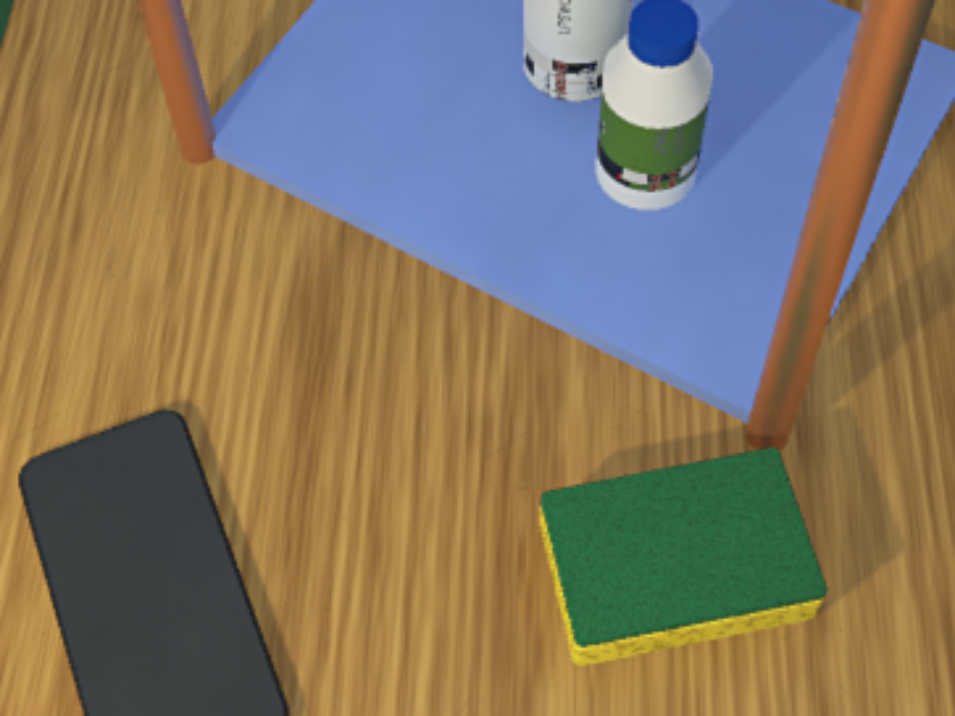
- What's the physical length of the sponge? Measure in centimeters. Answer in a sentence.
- The overall length of the sponge works out to 10.6 cm.
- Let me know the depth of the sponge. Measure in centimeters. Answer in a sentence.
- The sponge sits 62.6 cm from the camera.
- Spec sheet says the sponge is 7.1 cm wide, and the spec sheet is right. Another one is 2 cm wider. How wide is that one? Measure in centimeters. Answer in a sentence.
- It works out to 9.1 cm.
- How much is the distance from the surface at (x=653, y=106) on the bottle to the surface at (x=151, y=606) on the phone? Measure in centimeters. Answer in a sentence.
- The surface at (x=653, y=106) on the bottle and the surface at (x=151, y=606) on the phone are 30.7 cm apart.
